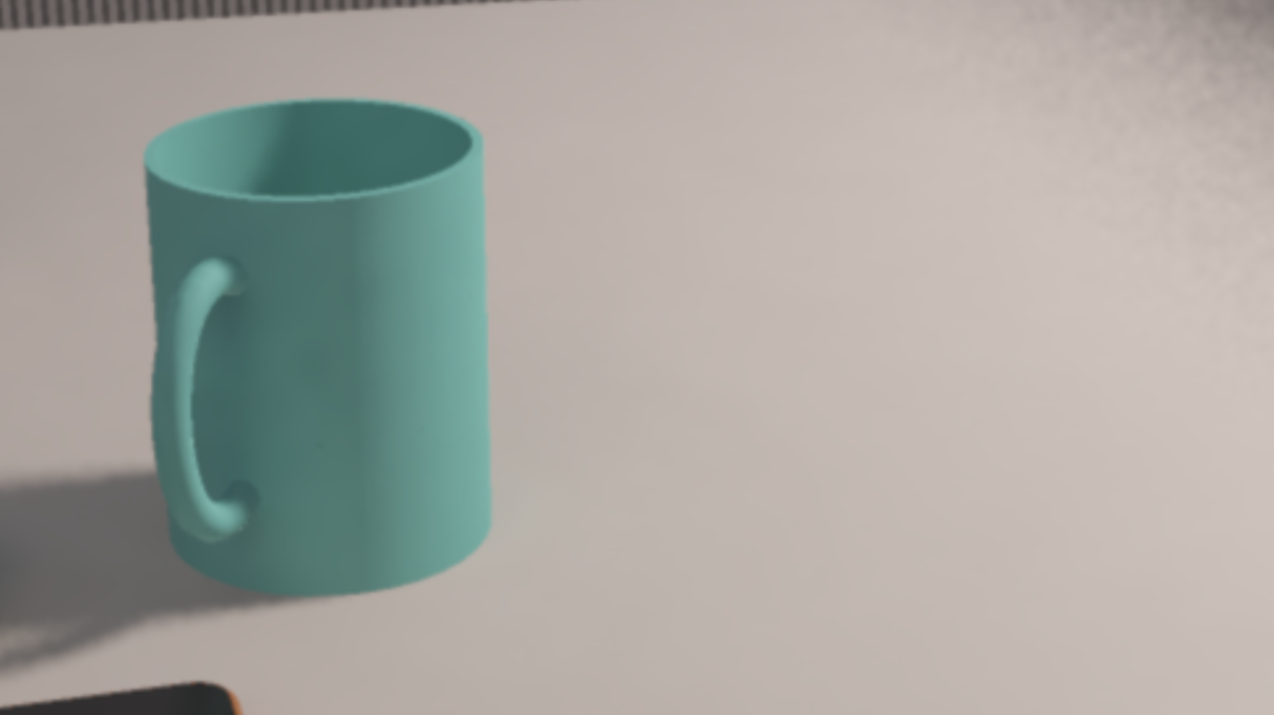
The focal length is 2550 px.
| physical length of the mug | 141 millimeters. |
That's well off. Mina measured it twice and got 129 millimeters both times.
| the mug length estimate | 129 millimeters. |
